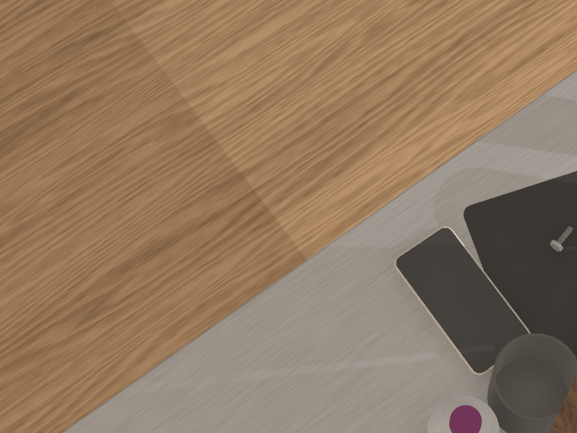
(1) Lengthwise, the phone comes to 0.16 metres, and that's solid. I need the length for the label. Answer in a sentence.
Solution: It's 0.16 metres long.
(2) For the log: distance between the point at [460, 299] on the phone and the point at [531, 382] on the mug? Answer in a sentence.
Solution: I get 0.13 metres.
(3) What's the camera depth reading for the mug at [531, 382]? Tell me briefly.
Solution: Depth: 1.8 metres.
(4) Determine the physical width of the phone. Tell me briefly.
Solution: 0.08 metres wide.
